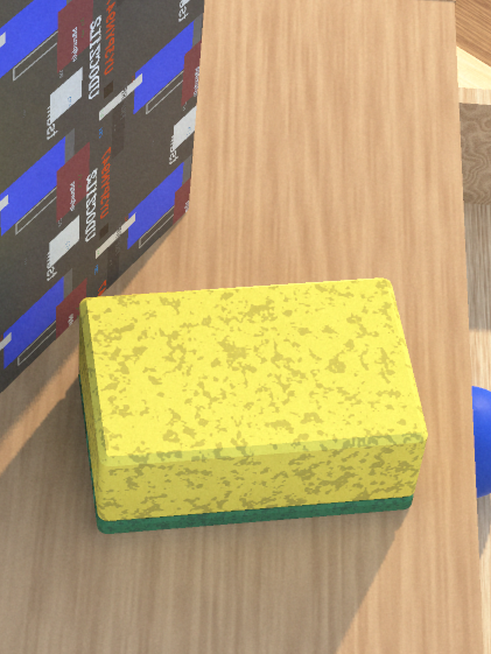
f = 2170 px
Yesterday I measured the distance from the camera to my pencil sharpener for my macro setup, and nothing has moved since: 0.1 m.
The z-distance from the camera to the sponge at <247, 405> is 0.621 m.
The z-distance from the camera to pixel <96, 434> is 0.613 m.
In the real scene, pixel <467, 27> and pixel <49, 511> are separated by 2.272 m, point to point.
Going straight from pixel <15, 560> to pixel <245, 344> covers 0.091 m.
